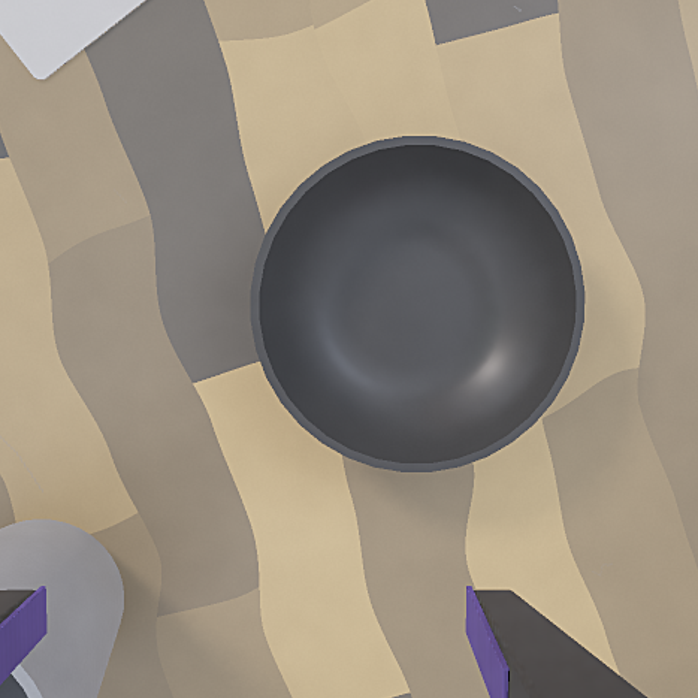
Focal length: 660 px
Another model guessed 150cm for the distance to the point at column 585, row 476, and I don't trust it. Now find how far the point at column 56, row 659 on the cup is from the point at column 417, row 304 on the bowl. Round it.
16cm
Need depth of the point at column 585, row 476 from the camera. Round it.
26cm
